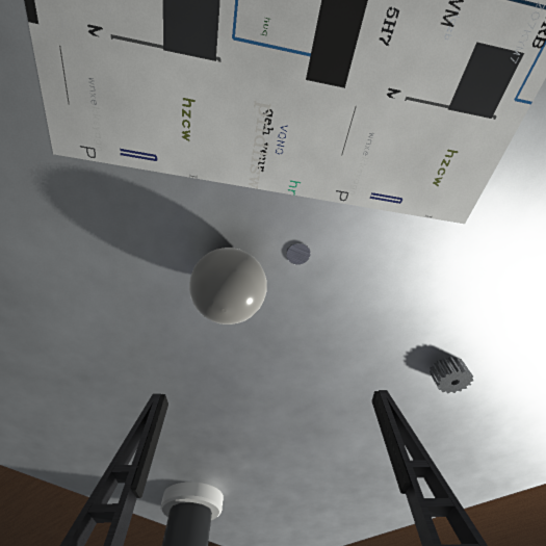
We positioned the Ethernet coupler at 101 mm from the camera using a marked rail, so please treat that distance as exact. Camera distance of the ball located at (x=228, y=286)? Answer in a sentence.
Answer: It's roughly 202 mm from the lens.
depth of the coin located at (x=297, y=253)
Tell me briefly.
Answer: About 246 mm from the camera.
